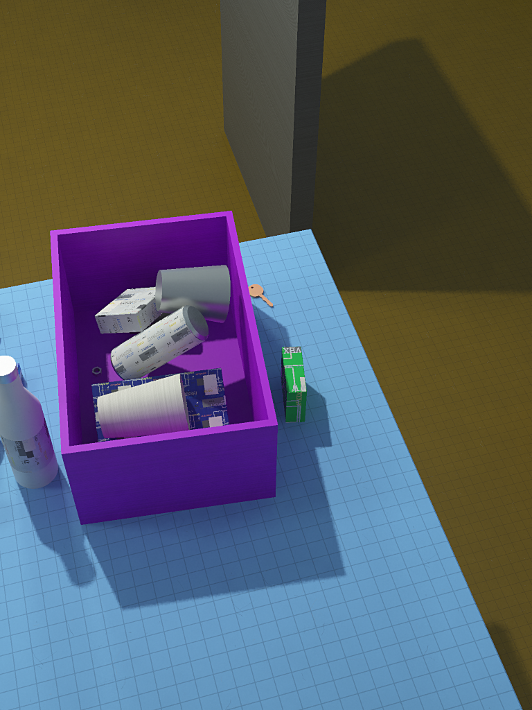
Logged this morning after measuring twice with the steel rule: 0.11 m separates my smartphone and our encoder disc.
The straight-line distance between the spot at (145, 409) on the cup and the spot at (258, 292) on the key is 0.38 m.
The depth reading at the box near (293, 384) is 1.37 m.
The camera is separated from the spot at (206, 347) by 1.5 m.
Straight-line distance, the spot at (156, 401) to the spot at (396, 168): 2.03 m.
